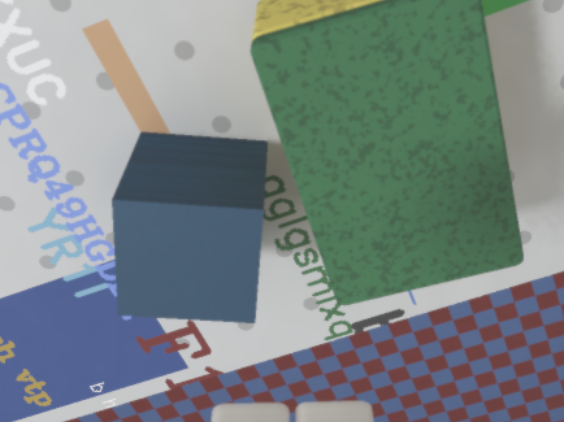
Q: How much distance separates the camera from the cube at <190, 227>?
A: It's roughly 19.2 cm from the lens.
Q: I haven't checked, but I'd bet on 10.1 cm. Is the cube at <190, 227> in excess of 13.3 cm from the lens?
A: Yes
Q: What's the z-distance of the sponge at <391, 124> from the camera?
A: Its depth is about 17.4 cm.
